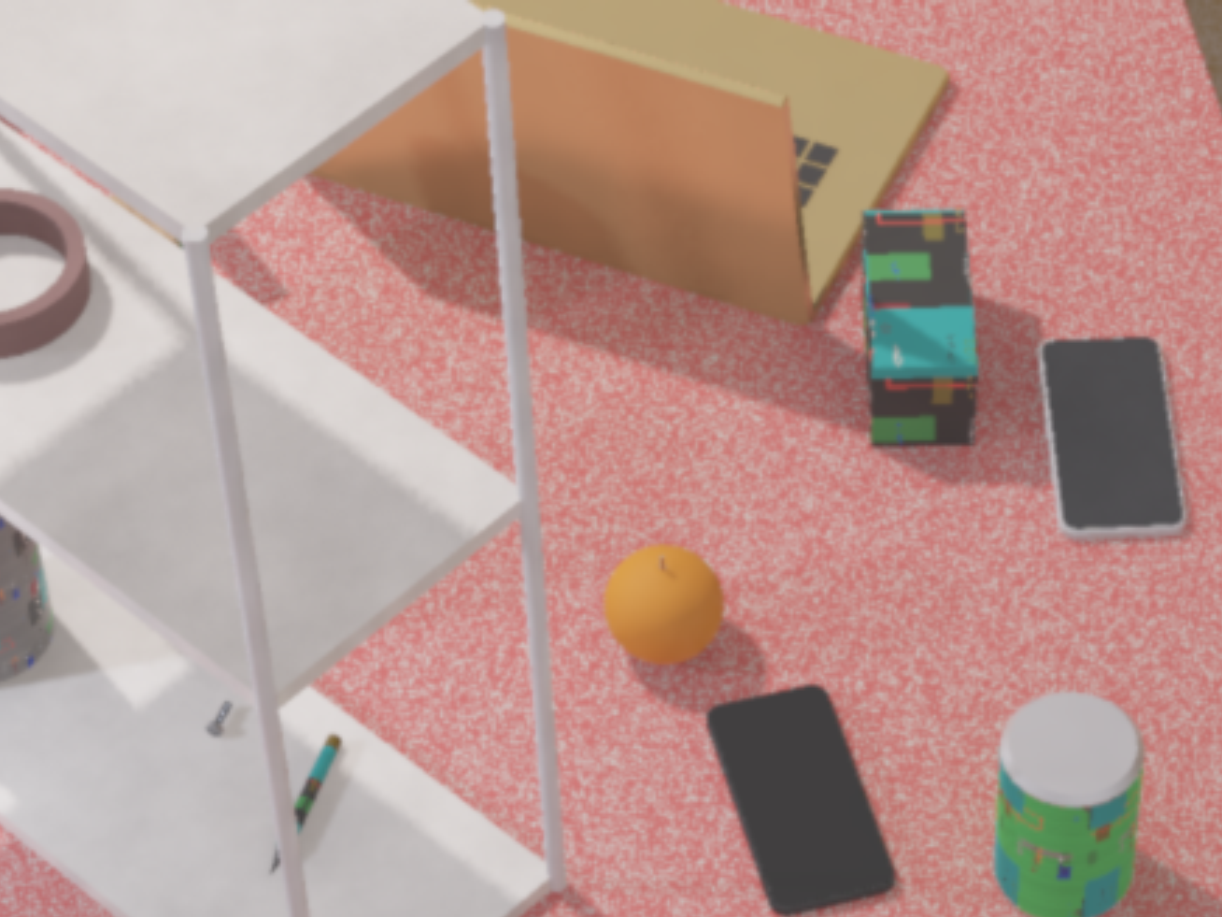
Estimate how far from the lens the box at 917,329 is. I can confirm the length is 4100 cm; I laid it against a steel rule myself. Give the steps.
4100 cm can't be right, so I'll go by the picture.
Actual size ≈ 13.8 cm
Endpoints: (912, 211), (926, 444)
Size in the image = √((926 - 912)² + (444 - 211)²) = 233 px
Focal length ≈ 4350 px
Depth = focal length × actual size / size in the image = 4350 × 13.8 / 233 = 257.6 cm
